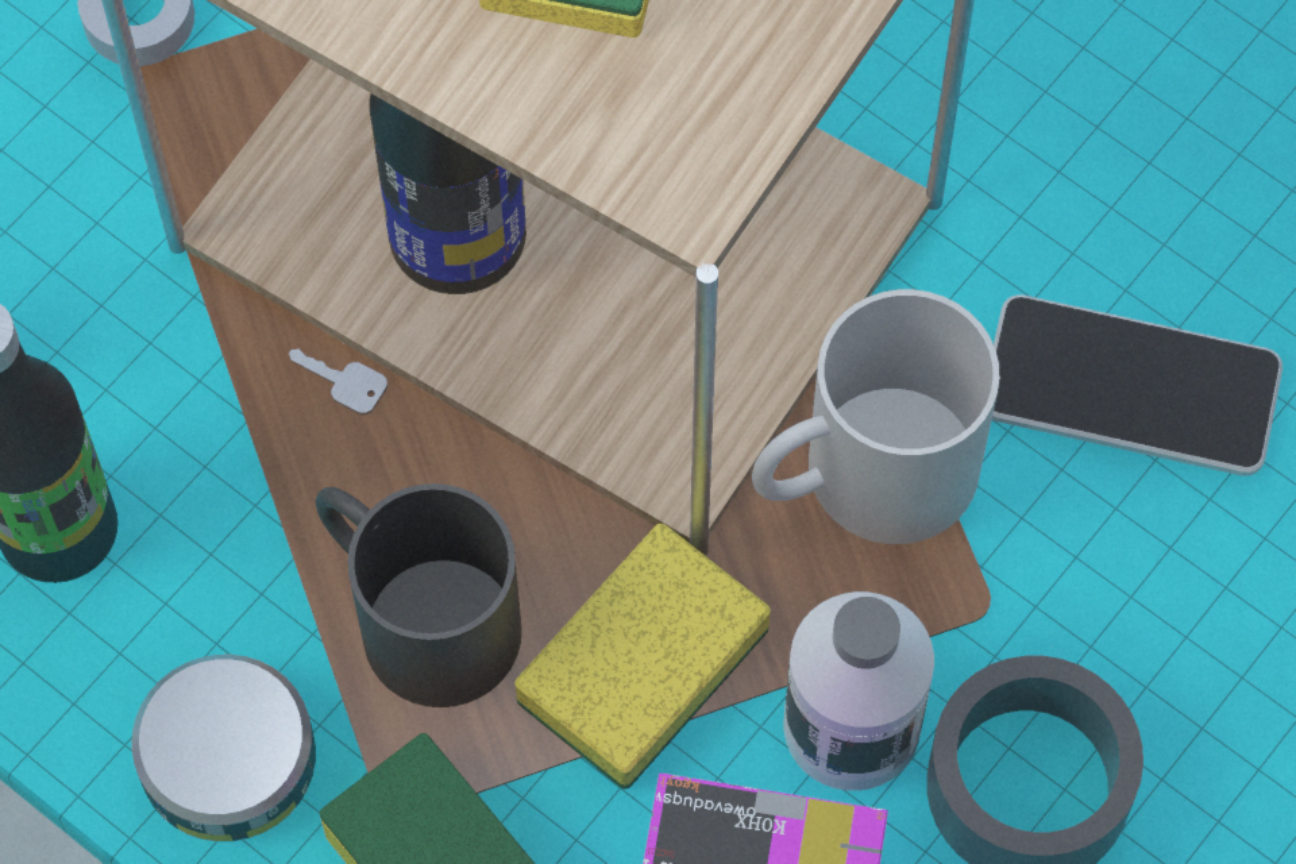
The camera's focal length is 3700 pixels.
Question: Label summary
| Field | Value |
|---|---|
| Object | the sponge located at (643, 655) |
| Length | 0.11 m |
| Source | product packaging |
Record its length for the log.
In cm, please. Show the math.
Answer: True size = 11.0 cm (your figure)
Answer: 11.0 cm
